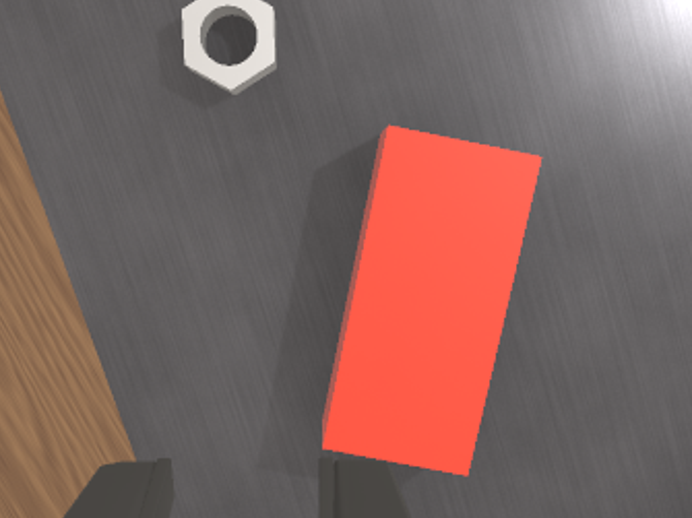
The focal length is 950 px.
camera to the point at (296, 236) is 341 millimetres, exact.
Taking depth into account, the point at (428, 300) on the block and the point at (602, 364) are 82 millimetres apart.
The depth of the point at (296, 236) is 341 millimetres.
